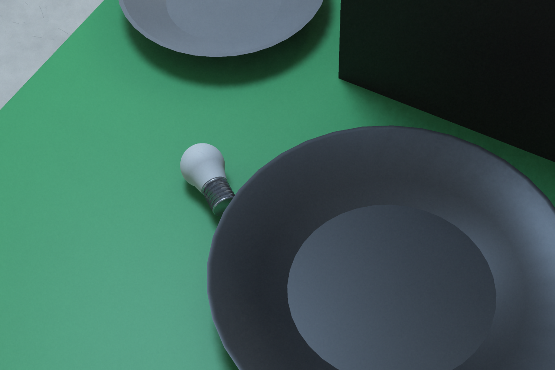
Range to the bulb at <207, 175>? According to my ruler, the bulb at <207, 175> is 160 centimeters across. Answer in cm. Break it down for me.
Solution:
160 centimeters can't be right, so I'll go by the picture.
Real size ≈ 2.2 cm
Edge pixels: (196, 188), (224, 165)
Size in pixels = √((224 - 196)² + (188 - 165)²) = 36 px
Focal length ≈ 1100 px
Distance = focal length × real size / size in pixels = 1100 × 2.2 / 36 = 67.2 cm
